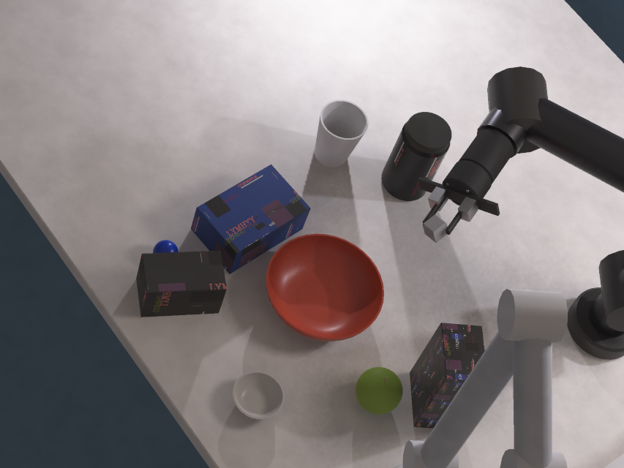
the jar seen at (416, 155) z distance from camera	7.2 feet.
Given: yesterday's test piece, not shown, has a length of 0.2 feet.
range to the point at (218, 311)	6.9 feet.
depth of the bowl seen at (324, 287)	7.1 feet.
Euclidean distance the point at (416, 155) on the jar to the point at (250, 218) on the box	0.9 feet.
